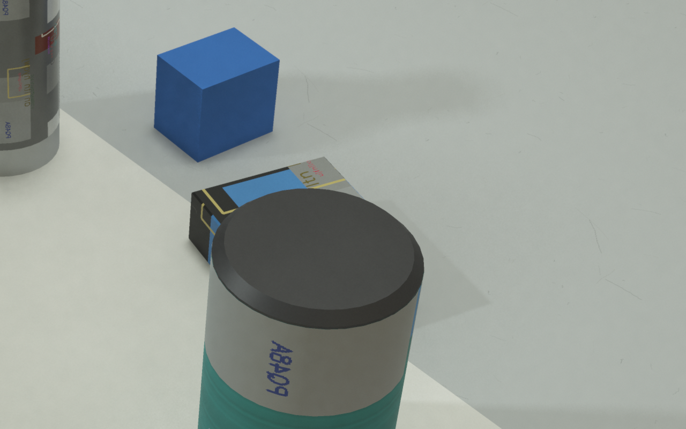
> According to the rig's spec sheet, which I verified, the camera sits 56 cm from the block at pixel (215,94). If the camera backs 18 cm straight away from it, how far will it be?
74 cm
